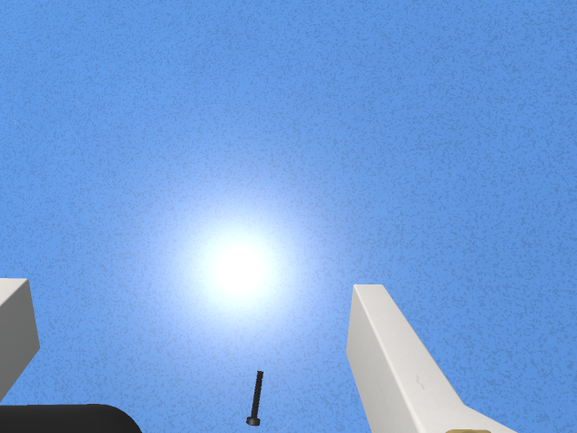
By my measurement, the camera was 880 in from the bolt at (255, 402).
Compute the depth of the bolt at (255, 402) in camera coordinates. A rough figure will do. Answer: About 7 in, going by the photo. Is 880 in a typo?
